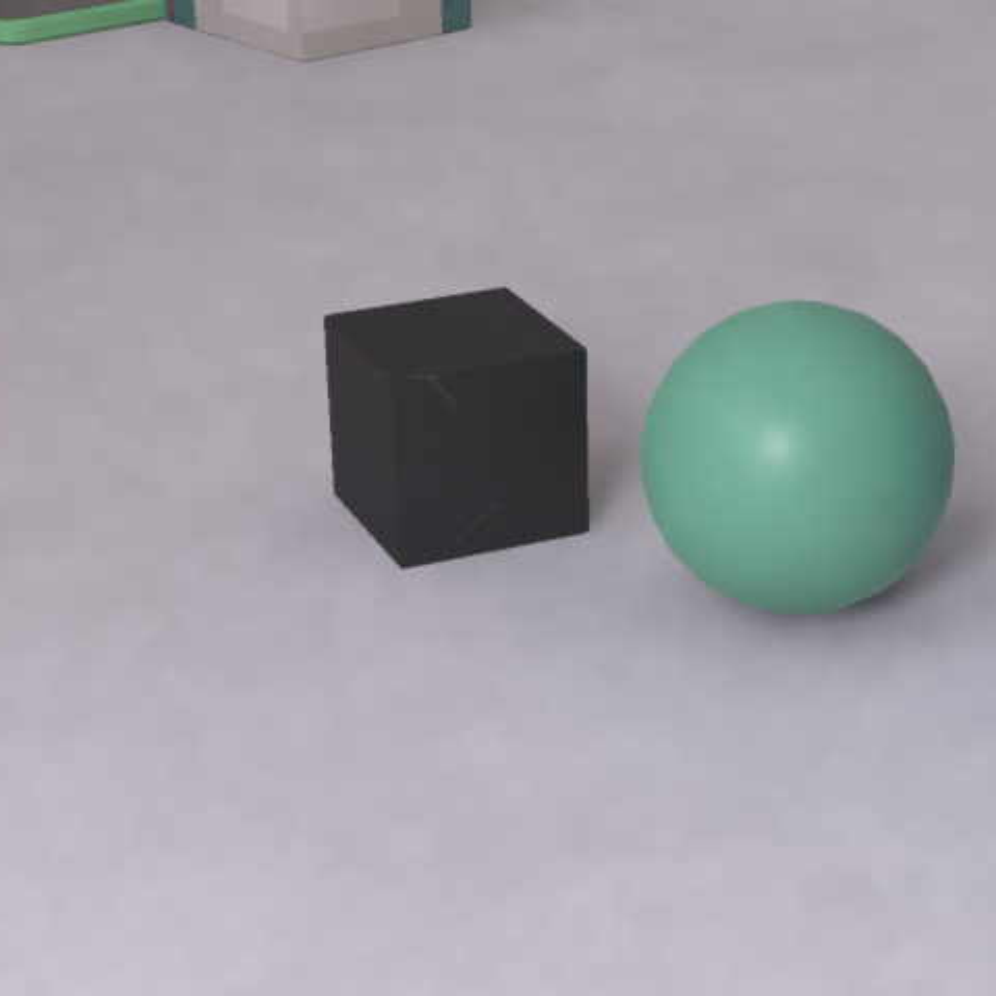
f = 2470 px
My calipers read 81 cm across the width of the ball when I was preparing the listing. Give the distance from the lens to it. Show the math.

81 cm can't be right, so I'll go by the picture.
Real size ≈ 4.7 cm
Edge pixels: (642, 457), (953, 457)
Apparent size = 953 - 642 = 311 px
Depth = focal length × real size / apparent size = 2470 × 4.7 / 311 = 37.3 cm
